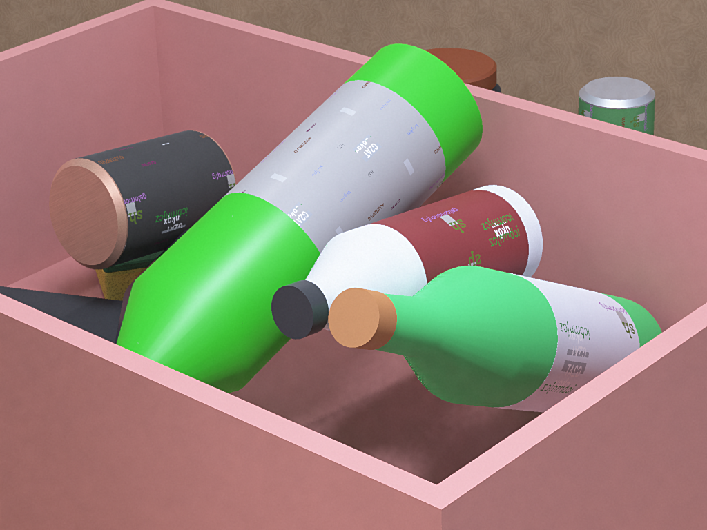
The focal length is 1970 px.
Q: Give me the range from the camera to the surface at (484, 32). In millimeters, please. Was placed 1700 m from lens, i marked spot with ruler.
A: I think there's been a mix-up: it looks like 1738 mm, not 1700 m.
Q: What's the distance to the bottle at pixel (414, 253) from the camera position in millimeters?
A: About 1098 mm.
